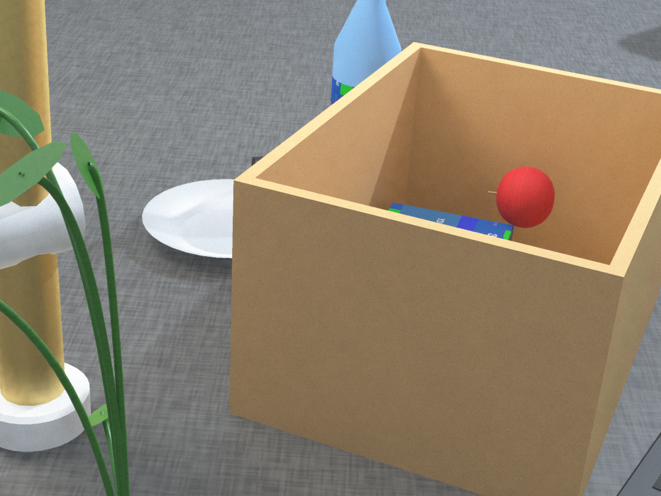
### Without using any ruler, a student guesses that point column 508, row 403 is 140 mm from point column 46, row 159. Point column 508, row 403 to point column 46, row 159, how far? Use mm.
Roughly 476 mm.

